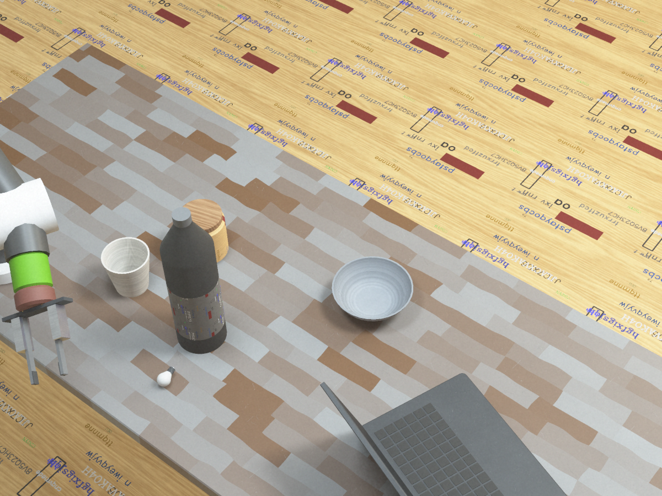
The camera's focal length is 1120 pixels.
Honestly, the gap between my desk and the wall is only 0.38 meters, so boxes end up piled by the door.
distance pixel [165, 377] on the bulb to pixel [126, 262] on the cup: 0.27 meters
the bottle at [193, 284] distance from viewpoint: 1.81 meters
